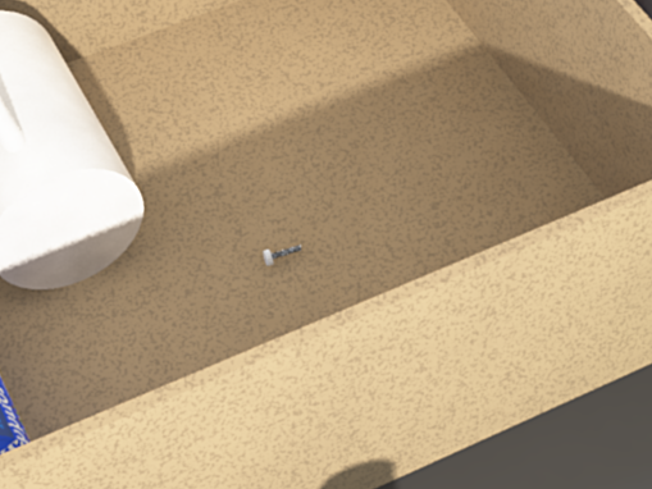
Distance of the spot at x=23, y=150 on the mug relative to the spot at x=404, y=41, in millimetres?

Roughly 225 mm.

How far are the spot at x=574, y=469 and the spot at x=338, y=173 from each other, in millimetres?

Roughly 193 mm.

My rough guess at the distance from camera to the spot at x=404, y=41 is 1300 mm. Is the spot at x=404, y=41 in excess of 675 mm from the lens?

Yes.

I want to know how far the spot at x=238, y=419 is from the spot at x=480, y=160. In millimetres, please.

Roughly 243 mm.

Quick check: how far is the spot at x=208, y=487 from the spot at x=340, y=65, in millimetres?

Roughly 286 mm.

